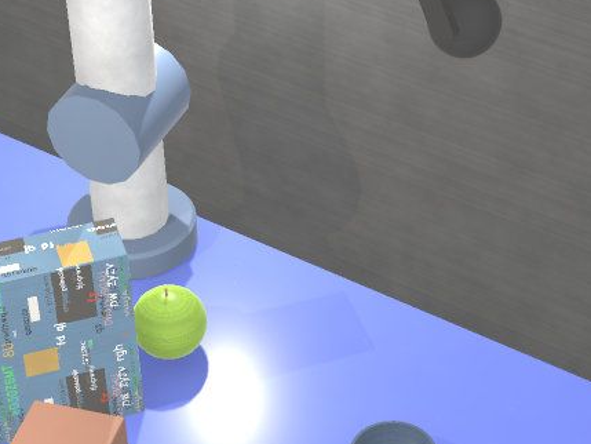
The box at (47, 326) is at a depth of 1.6 m.
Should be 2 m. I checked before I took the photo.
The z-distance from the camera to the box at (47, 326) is 2 m.
